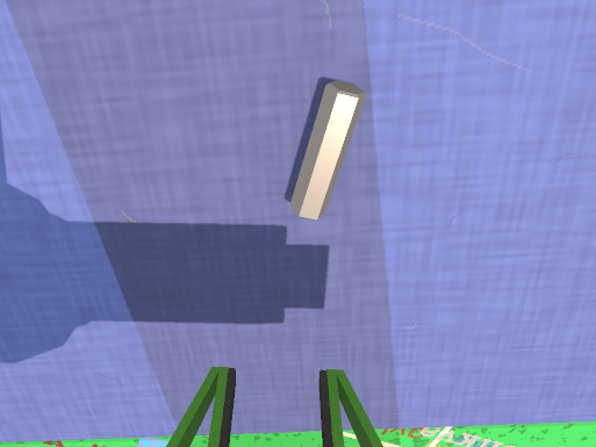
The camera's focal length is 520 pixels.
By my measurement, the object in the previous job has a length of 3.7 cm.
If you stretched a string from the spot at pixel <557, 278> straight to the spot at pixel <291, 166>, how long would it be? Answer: 8.6 cm
